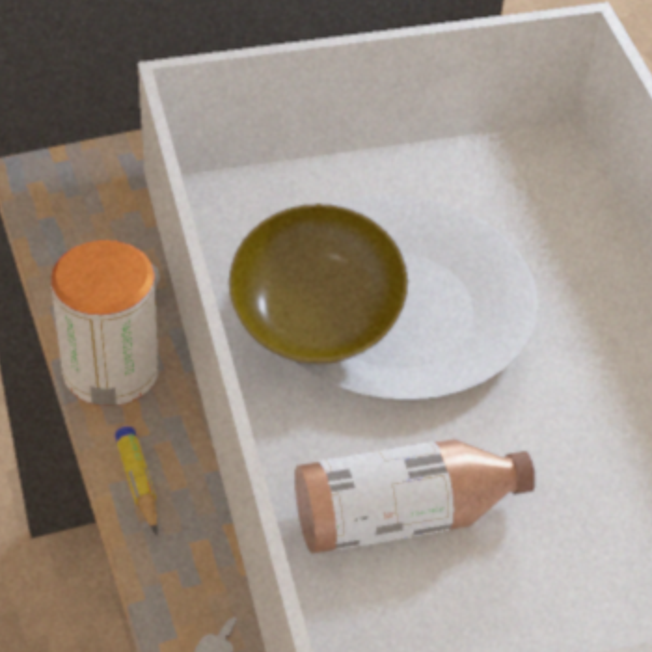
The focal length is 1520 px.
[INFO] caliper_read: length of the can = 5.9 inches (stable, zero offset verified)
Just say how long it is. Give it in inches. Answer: It's 5.9 inches long.
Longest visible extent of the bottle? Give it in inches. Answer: It's 7.9 inches long.
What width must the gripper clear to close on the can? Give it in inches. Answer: 3.4 inches
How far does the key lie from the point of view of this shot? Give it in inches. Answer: It's 48.7 inches away.
